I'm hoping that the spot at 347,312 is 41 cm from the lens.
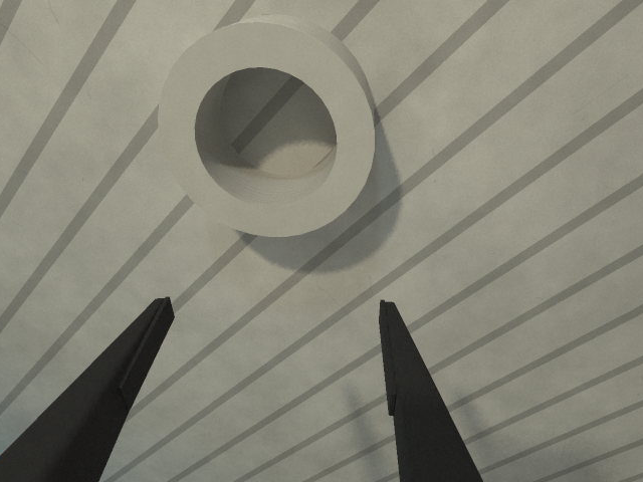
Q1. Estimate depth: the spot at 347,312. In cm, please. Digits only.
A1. 34.8

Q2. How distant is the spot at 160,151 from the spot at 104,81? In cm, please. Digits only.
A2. 5.1

